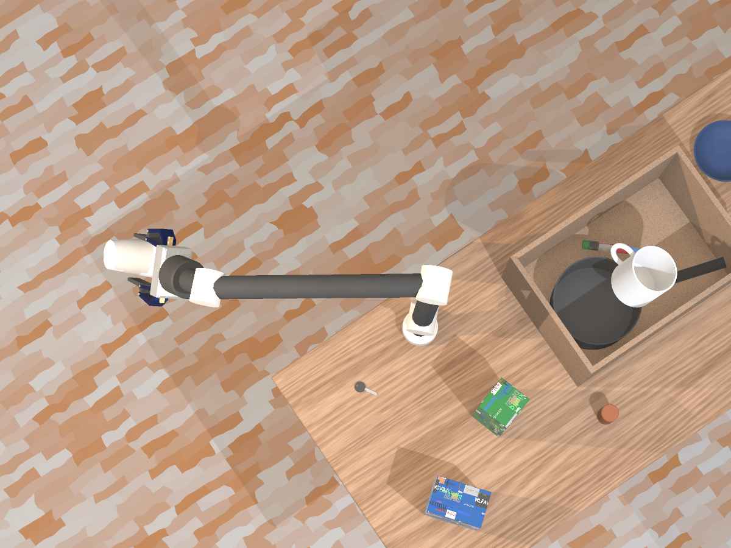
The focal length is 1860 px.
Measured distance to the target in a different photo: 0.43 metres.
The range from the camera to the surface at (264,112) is 4.61 metres.
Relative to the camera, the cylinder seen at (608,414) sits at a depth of 3.53 metres.
